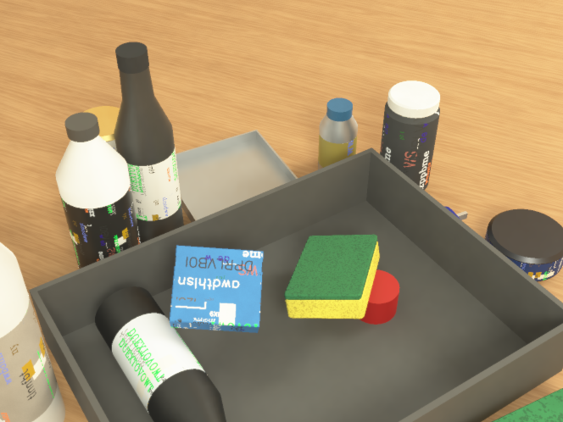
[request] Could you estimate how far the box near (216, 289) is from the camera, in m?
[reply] Approximately 0.689 m
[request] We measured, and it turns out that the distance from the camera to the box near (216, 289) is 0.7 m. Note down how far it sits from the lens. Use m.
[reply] 0.7 m
